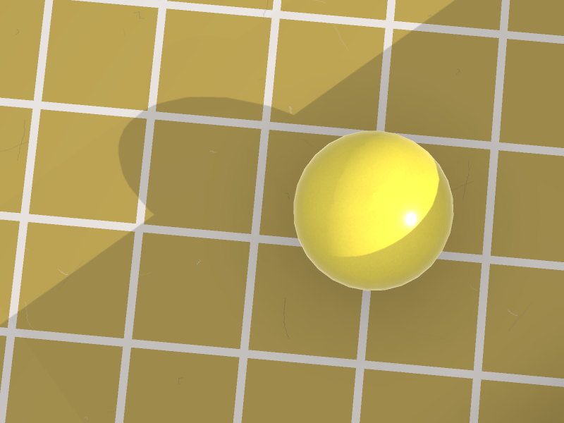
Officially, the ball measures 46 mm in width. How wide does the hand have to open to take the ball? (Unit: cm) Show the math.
Actual size = 4.6 cm (as stated)
There's nothing to calculate: the width is 4.6 cm.
